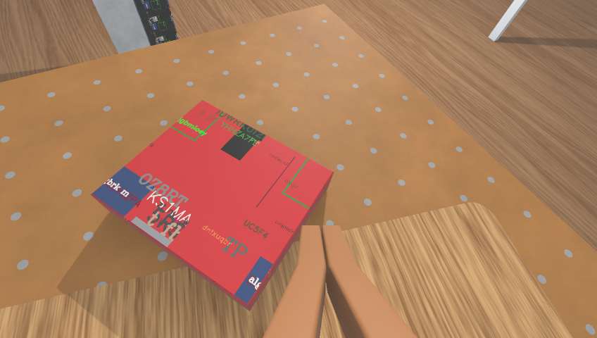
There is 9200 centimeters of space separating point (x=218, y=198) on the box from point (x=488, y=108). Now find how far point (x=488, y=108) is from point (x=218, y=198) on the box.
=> Roughly 159.2 centimeters. The 9200 centimeters figure must have the wrong number or unit.
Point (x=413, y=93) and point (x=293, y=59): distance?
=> about 14 centimeters
